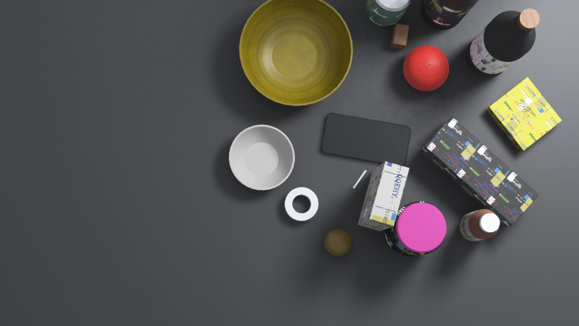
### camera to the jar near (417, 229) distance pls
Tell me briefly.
The range from the camera to the jar near (417, 229) is 1.95 m.

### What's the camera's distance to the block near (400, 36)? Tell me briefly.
In camera coordinates, the block near (400, 36) has a depth of 2.08 m.

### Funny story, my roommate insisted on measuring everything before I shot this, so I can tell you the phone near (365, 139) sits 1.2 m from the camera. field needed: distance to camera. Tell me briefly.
The z-distance from the camera to the phone near (365, 139) is 1.2 m.

